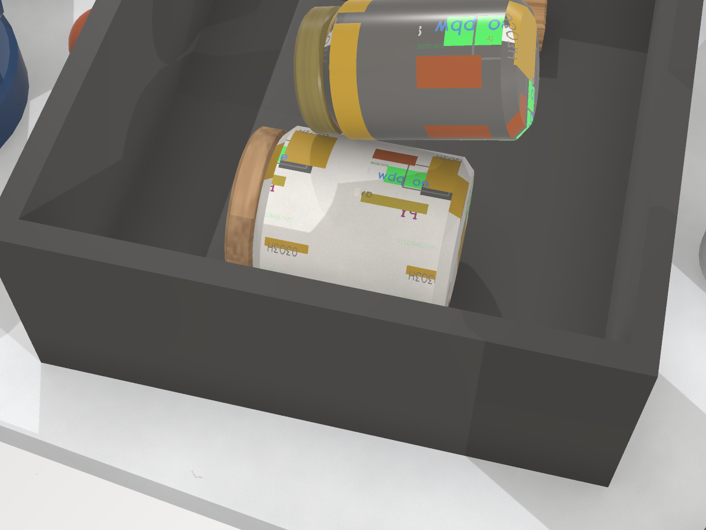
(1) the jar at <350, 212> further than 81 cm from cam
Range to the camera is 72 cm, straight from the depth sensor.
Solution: no
